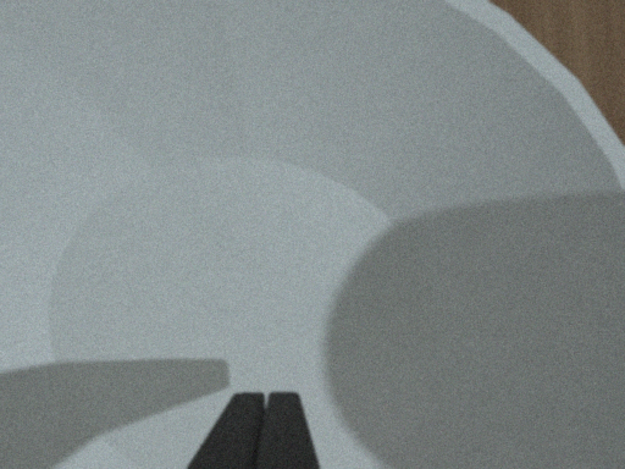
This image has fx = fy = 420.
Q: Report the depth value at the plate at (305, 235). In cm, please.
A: 10 centimeters.
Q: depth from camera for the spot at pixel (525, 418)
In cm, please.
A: 10.4 centimeters.
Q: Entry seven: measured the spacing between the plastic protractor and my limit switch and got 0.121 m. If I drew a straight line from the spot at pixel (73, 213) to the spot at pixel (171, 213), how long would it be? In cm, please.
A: 2.3 centimeters.
